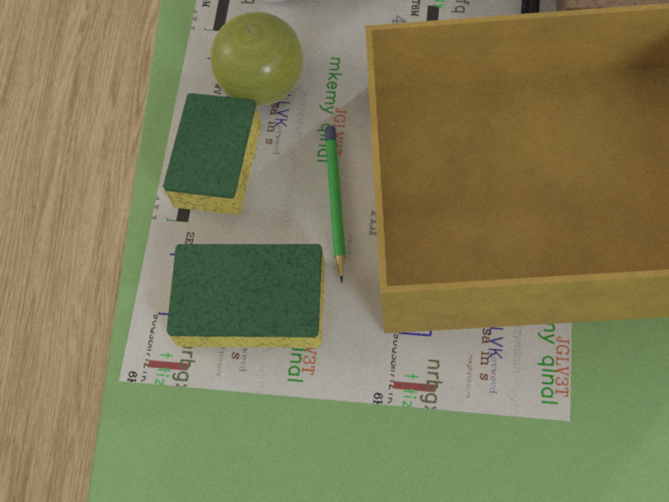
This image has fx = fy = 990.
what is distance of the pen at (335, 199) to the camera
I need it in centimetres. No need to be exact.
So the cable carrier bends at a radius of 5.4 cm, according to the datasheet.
The camera is 81 cm from the pen at (335, 199).
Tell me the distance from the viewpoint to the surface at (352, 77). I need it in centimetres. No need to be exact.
Its depth is about 86 cm.
